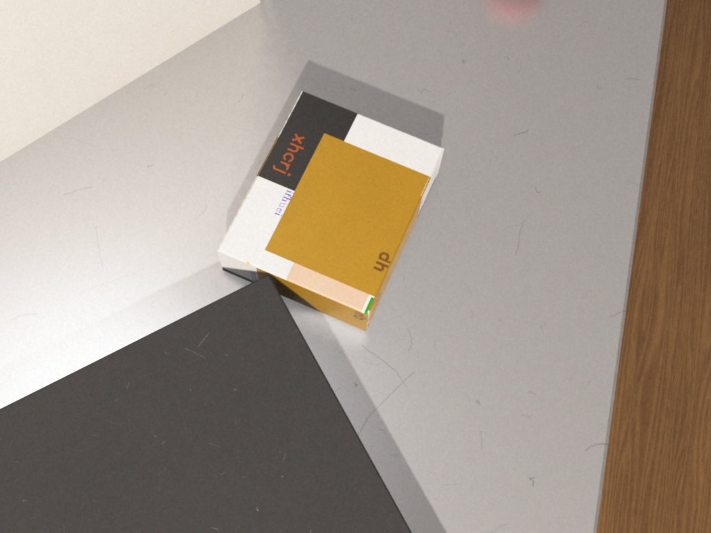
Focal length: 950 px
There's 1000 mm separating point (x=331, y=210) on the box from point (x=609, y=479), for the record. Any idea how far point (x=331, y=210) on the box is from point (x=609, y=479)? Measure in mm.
According to the information above, 1000 mm.
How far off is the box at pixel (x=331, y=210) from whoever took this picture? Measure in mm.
The depth is 422 mm.
